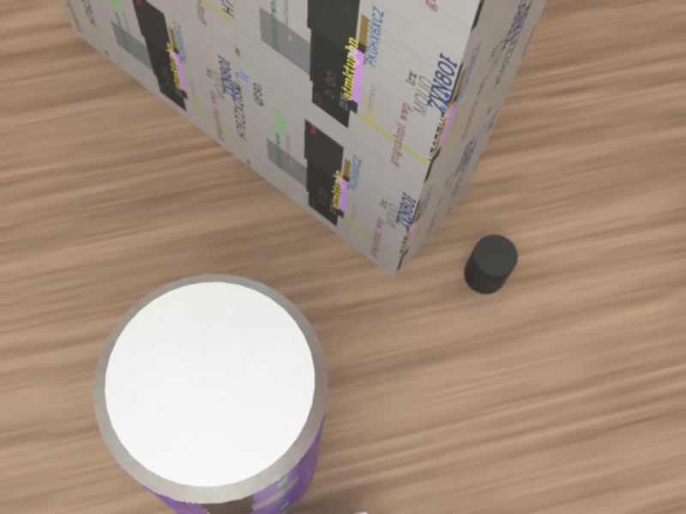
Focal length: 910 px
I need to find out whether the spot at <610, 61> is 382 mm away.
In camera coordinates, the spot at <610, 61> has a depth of 444 mm.
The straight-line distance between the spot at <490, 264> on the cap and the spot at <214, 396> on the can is 161 mm.
